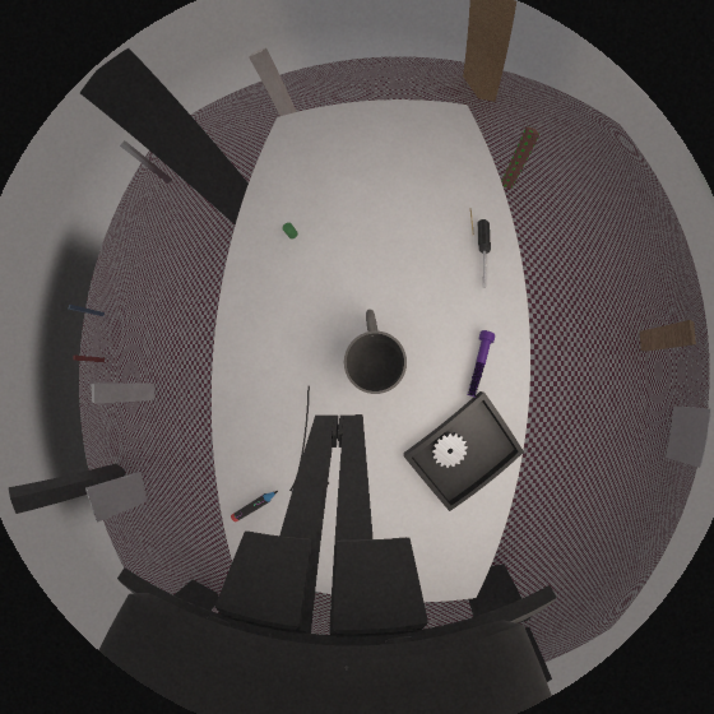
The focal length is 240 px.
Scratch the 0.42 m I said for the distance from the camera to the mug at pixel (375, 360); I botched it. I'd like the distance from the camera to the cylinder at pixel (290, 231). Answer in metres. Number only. 0.38
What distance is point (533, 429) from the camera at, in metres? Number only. 1.112
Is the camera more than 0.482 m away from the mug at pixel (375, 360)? No.
